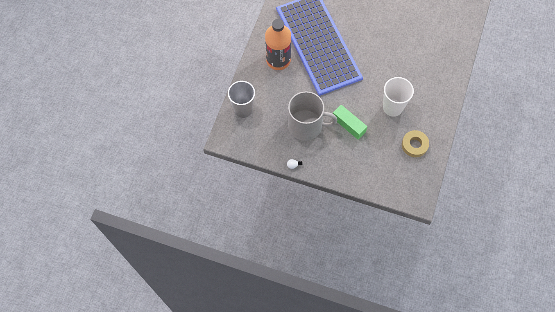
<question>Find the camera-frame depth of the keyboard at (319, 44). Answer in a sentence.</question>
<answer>The distance between the lens and the keyboard at (319, 44) is 6.2ft.</answer>
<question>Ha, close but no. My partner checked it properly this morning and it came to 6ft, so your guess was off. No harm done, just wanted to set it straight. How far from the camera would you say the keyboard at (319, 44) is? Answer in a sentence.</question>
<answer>The keyboard at (319, 44) is at a depth of 6ft.</answer>
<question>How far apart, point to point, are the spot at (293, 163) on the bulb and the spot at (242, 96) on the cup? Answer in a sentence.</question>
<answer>The vector from the spot at (293, 163) on the bulb to the spot at (242, 96) on the cup has a length of 0.7ft.</answer>
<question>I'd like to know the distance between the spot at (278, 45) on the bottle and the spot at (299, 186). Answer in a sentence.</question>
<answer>The direct distance between the spot at (278, 45) on the bottle and the spot at (299, 186) works out to 2.4ft.</answer>
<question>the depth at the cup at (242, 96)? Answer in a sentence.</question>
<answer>Measured from the camera, the cup at (242, 96) is 5.8ft away.</answer>
